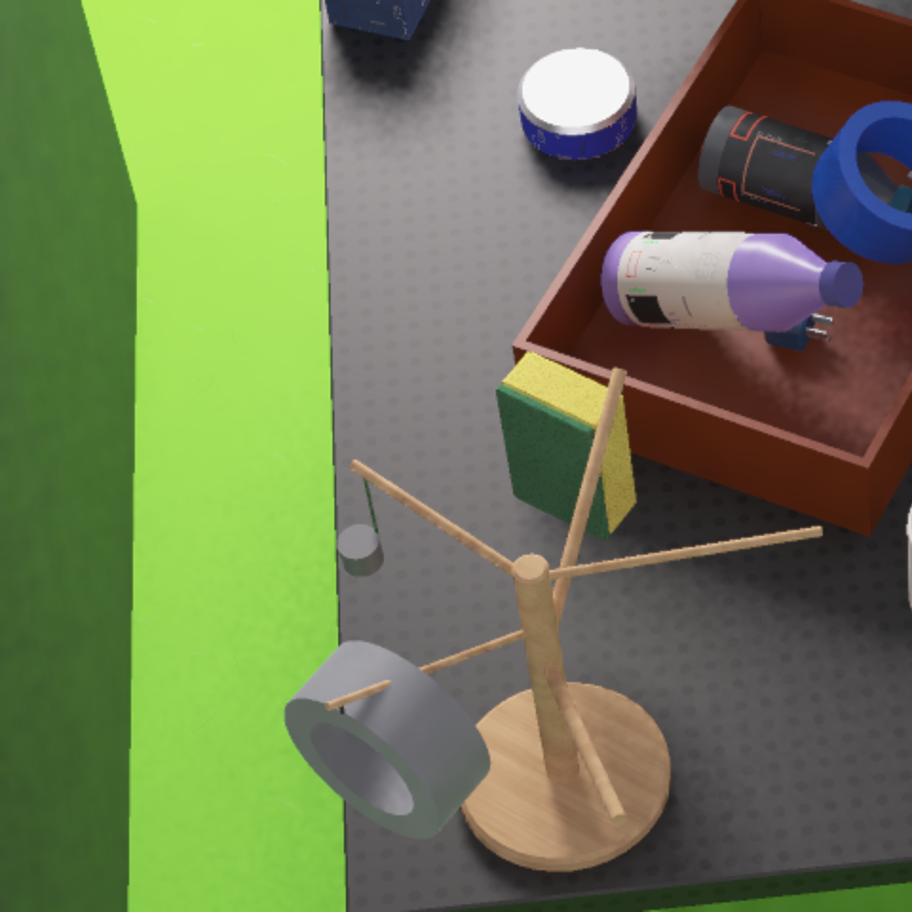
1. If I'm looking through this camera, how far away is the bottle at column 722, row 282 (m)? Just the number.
2.35
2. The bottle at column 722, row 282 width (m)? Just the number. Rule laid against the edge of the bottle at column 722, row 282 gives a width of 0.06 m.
0.06
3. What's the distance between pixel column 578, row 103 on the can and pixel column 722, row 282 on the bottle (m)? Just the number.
0.25
